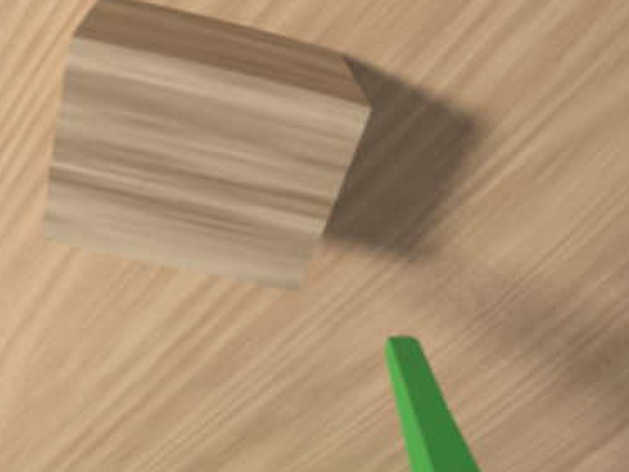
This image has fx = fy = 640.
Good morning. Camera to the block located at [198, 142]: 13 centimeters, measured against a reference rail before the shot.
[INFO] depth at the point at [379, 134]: 18 centimeters
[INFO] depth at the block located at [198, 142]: 13 centimeters
